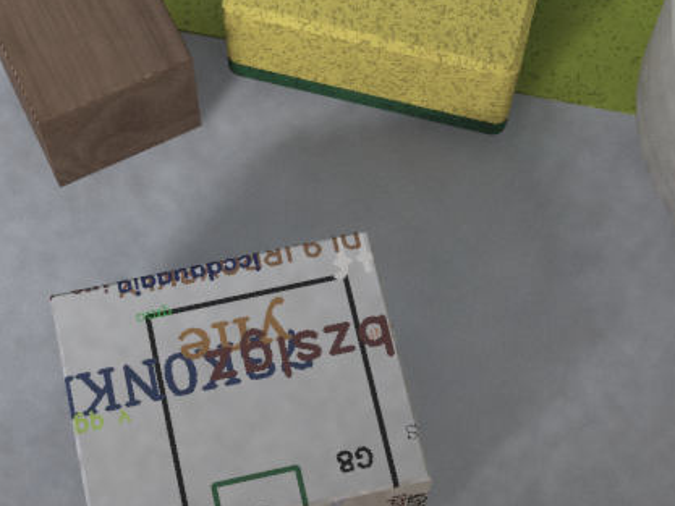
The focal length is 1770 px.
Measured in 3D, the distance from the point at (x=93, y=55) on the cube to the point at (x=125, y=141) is 31 millimetres.
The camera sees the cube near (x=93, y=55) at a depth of 412 millimetres.
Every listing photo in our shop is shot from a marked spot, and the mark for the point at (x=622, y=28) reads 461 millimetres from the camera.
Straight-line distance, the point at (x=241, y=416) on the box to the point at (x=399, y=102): 116 millimetres.
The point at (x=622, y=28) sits 461 millimetres from the camera.
